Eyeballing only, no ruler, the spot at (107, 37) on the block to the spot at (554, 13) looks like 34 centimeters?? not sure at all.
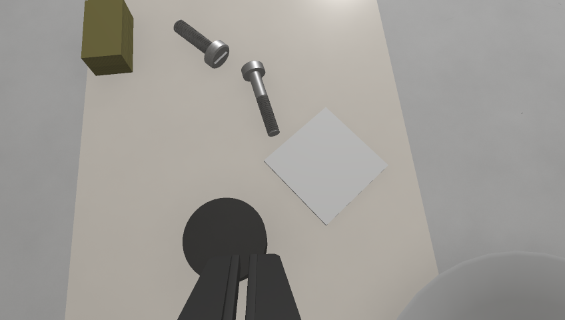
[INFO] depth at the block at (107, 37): 30 centimeters
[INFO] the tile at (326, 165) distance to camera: 29 centimeters
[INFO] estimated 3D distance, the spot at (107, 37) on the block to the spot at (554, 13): 40 centimeters
